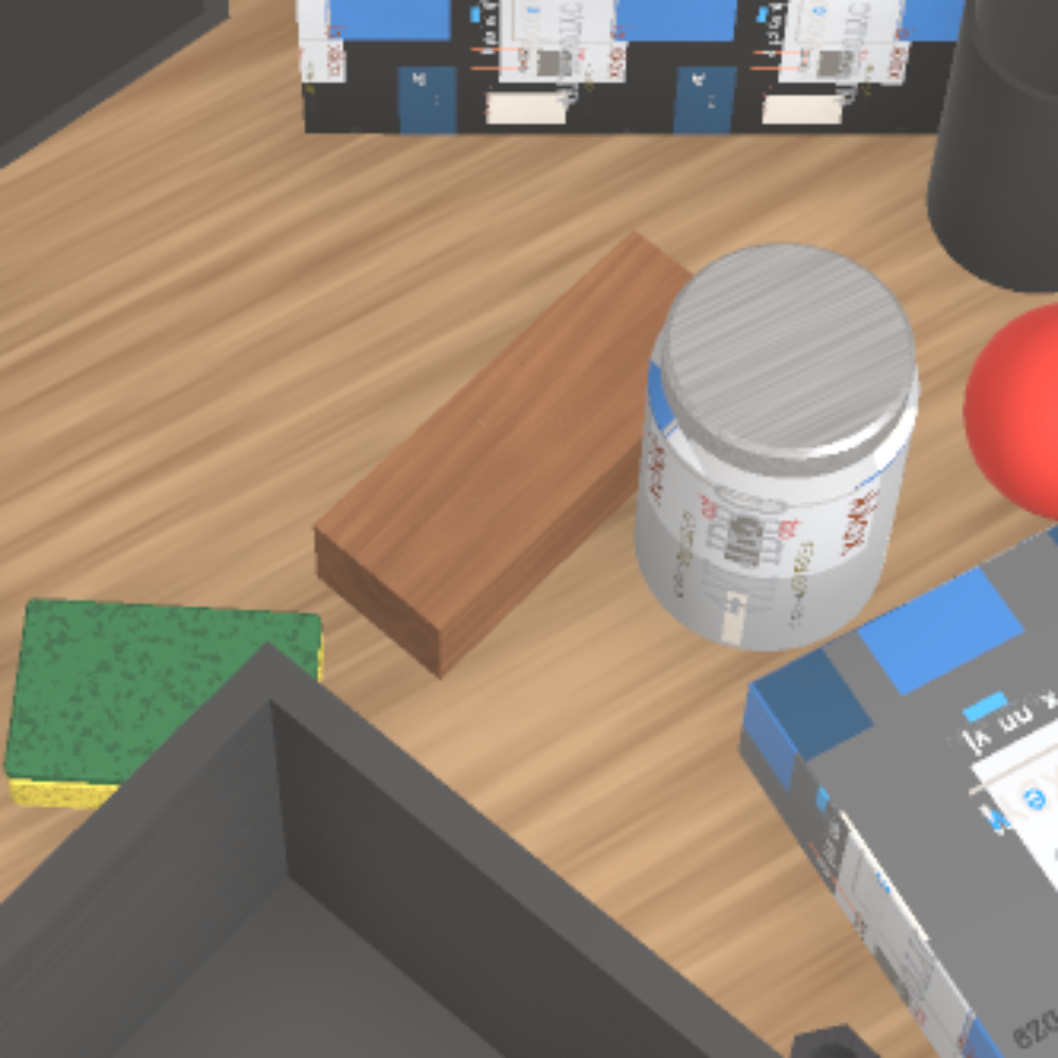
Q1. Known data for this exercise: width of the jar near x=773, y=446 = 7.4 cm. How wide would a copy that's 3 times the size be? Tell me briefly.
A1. It works out to 22.2 cm.

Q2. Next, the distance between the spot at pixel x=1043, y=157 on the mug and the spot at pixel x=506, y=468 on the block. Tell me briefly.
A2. I get 18.8 cm.

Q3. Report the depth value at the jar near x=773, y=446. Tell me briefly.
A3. Depth: 96.2 cm.

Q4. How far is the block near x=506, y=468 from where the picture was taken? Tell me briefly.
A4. The camera is 105.7 cm from the block near x=506, y=468.

